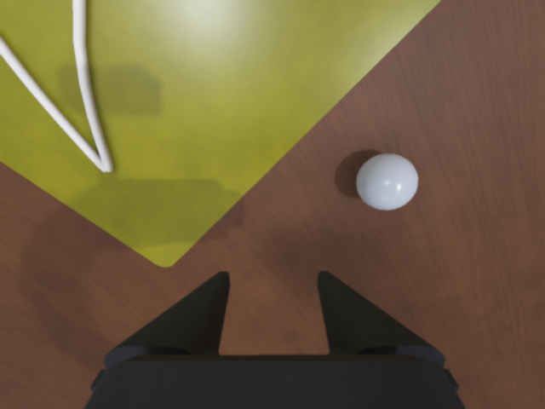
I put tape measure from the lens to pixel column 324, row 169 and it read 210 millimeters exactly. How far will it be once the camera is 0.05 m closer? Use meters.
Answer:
0.16 m
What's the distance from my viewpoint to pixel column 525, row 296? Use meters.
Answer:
Around 0.266 m
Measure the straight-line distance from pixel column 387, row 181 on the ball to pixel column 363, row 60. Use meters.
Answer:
Around 0.087 m
